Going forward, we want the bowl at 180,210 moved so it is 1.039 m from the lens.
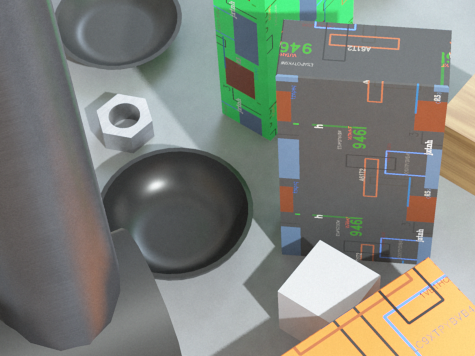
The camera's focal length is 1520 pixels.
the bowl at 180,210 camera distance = 0.939 m
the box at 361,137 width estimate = 0.089 m
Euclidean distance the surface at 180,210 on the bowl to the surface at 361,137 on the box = 0.166 m
